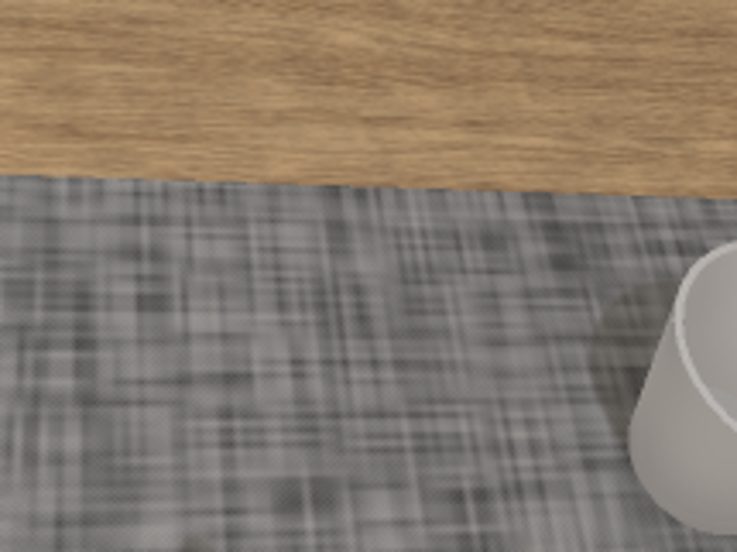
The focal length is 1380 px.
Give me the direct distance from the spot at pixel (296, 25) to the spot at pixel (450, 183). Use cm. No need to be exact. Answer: 28 cm or so.
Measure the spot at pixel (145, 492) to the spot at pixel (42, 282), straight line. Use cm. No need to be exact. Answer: That's roughly 9 cm.
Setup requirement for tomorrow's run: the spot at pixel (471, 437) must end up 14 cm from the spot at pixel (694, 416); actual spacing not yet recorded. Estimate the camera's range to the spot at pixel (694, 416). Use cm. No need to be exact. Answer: About 46 cm.
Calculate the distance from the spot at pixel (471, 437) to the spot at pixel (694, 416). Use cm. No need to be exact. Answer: I get 9 cm.
